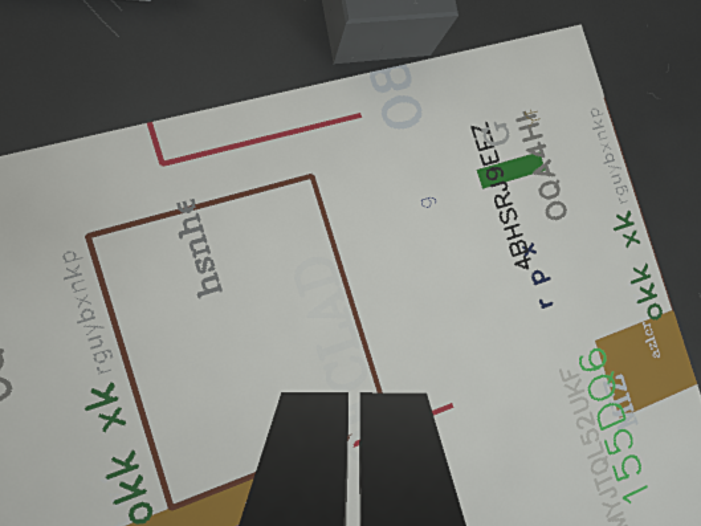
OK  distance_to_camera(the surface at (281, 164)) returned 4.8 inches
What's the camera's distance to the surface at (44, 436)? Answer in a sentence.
The camera is 4.3 inches from the surface at (44, 436).
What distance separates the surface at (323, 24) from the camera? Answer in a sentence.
It's 5 inches away.
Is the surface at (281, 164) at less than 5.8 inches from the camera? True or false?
True
